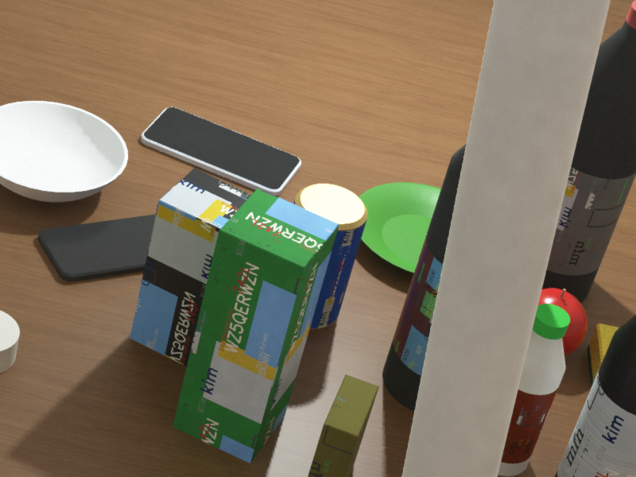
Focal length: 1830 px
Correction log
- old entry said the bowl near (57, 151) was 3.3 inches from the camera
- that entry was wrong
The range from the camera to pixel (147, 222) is 68 inches.
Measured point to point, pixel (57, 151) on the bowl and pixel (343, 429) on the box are 20 inches apart.
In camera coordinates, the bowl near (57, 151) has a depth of 70.5 inches.
